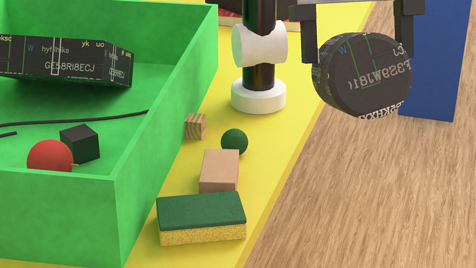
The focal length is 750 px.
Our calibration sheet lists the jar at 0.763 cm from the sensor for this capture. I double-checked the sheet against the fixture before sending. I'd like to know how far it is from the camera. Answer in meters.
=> Roughly 0.763 m. The 0.763 cm figure must have the wrong number or unit.
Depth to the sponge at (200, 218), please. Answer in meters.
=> Around 0.893 m.
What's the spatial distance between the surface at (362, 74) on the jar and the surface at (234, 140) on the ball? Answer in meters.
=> Around 0.332 m.
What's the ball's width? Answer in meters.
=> Around 0.039 m.
